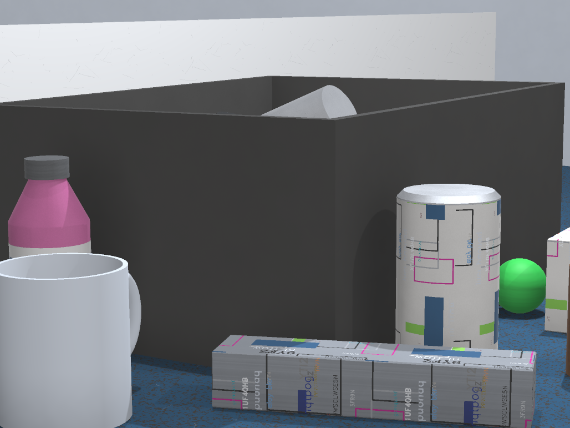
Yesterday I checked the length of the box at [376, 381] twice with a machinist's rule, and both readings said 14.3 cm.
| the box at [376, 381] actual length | 14.3 cm |
